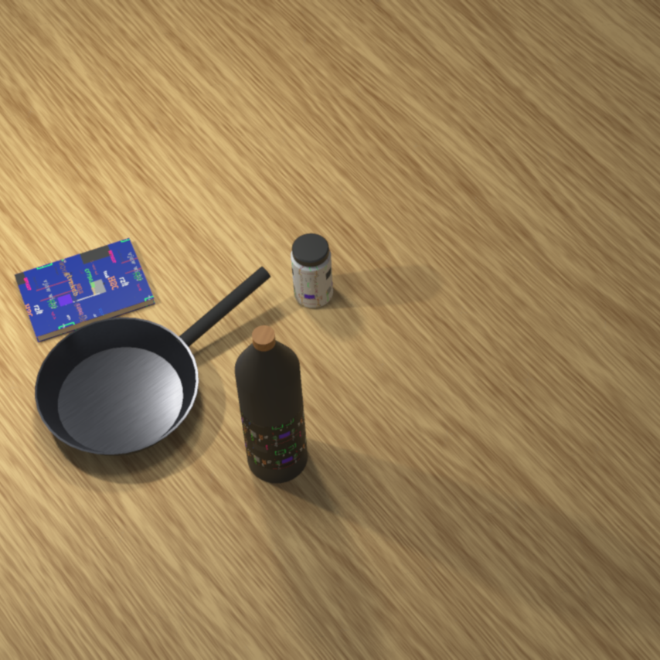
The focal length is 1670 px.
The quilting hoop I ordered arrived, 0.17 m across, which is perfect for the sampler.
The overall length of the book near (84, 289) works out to 0.2 m.
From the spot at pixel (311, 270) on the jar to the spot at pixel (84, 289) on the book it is 0.4 m.
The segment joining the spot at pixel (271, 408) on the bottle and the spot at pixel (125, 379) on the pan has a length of 0.4 m.
